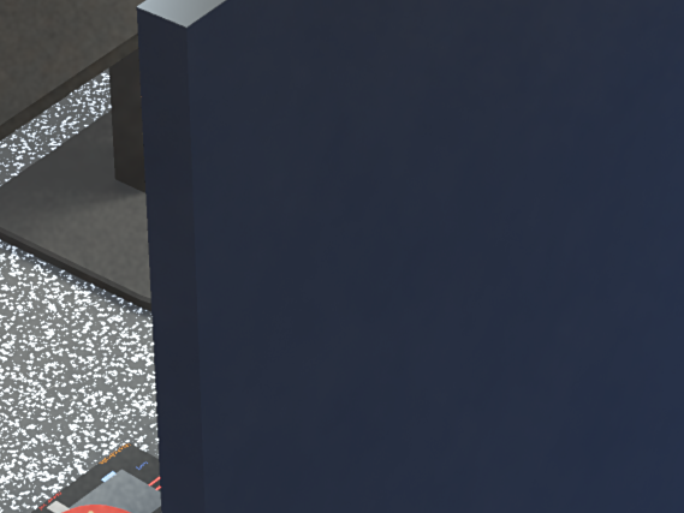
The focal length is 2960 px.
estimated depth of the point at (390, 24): 1008 millimetres.
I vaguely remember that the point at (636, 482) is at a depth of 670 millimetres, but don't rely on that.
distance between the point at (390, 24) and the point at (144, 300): 764 millimetres.
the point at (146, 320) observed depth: 1751 millimetres.
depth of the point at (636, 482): 1341 millimetres.
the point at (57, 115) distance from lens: 1922 millimetres.
